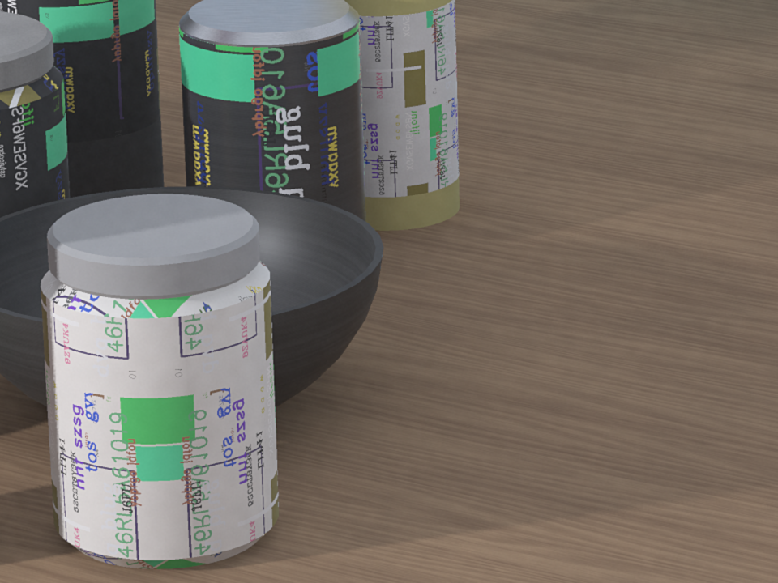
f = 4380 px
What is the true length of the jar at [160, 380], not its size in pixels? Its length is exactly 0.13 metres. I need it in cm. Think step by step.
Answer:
True size ≈ 13.0 cm (as stated)
So the length is 13.0 cm.
